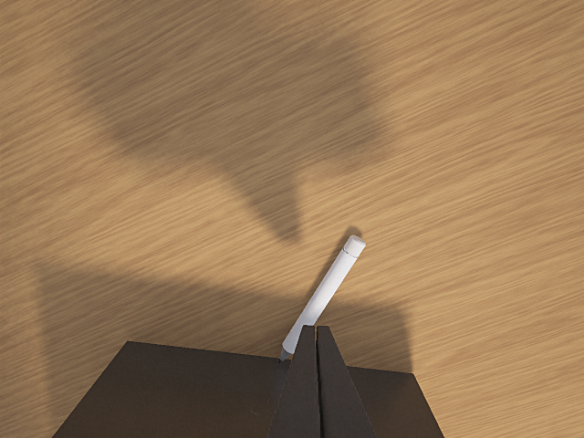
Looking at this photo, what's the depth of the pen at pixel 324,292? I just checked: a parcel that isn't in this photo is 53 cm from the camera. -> 18.9 cm
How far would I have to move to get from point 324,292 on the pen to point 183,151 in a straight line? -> 11.8 cm
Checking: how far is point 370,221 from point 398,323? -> 7.6 cm
